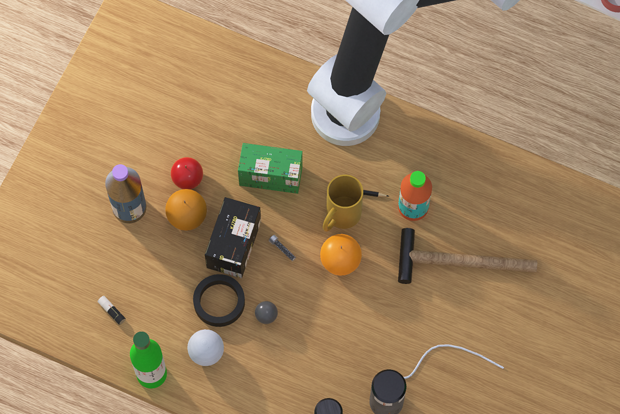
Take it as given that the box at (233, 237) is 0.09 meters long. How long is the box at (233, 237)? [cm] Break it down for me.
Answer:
Physical size = 9.0 cm (from the question)
So the length is 9.0 cm.
